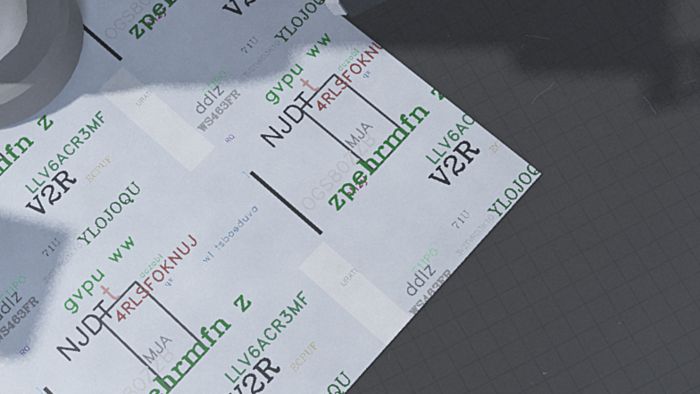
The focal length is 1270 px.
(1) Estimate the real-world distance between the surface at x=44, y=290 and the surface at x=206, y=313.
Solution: About 0.09 m.
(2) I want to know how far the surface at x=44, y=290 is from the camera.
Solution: About 0.677 m.
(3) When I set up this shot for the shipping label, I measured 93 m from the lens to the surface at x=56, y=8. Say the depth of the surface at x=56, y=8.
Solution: That 93 m doesn't fit this picture. I'd estimate 0.689 m.
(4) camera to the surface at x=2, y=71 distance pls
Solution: About 0.68 m.
